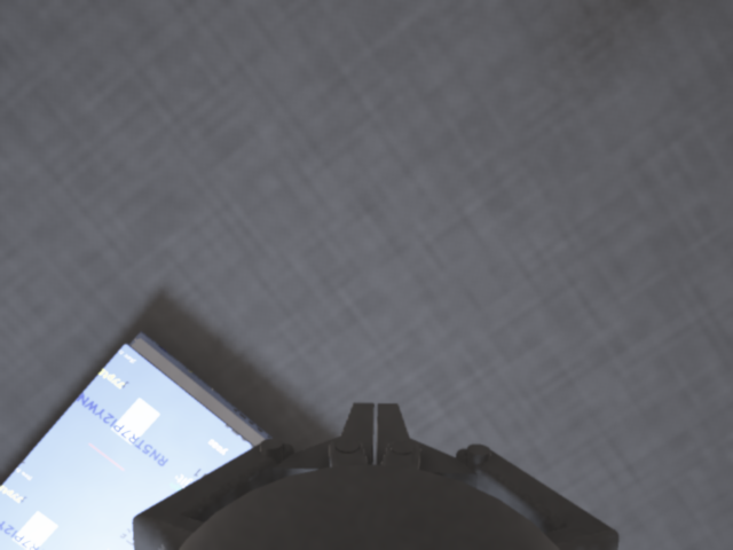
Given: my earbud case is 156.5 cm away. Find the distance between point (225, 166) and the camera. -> 19.8 cm
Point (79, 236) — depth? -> 20.4 cm
